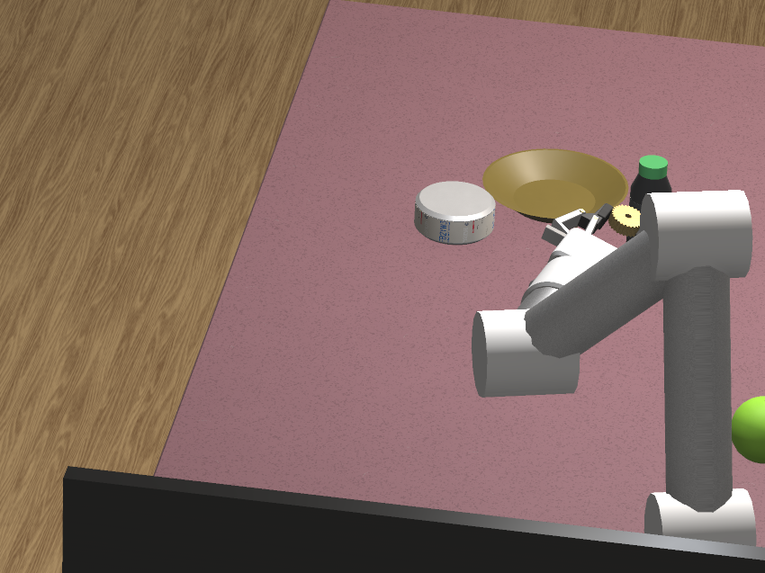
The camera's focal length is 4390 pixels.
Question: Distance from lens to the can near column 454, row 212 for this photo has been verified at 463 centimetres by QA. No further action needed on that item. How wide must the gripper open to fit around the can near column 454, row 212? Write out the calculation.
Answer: Distance ~ 463.0 cm (from the question)
Edge pixels: (415, 210), (494, 215)
Span in pixels = sqrt((494 - 415)**2 + (215 - 210)**2) = 79 px
True span = distance * span in pixels / focal length = 463.0 * 79 / 4390 = 8.3 cm
